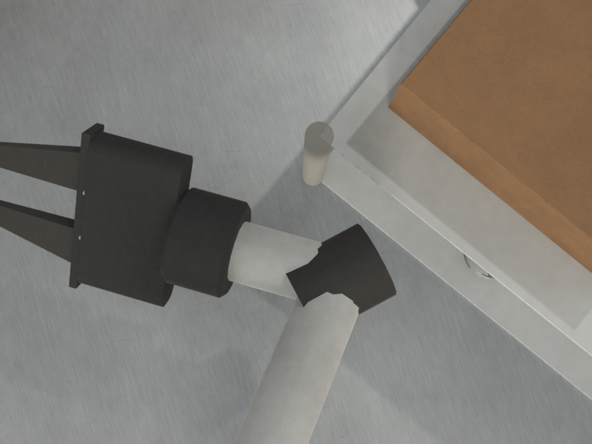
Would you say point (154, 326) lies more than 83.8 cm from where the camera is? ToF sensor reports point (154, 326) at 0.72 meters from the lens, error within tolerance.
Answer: No
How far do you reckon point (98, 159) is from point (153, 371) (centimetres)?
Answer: 29.3 cm
